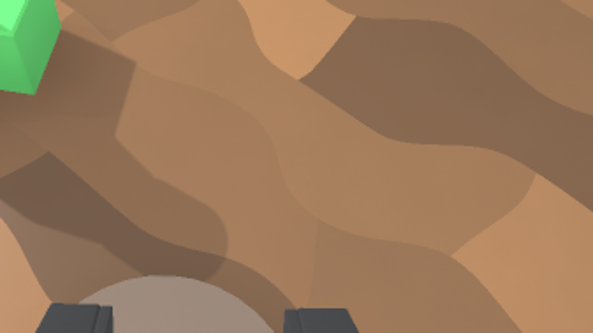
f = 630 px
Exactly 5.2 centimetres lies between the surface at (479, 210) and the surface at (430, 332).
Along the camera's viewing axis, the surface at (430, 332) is 22.3 centimetres out.
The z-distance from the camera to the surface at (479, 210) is 24.9 centimetres.
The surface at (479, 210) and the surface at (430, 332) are 5.2 centimetres apart.
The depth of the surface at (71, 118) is 24.5 centimetres.
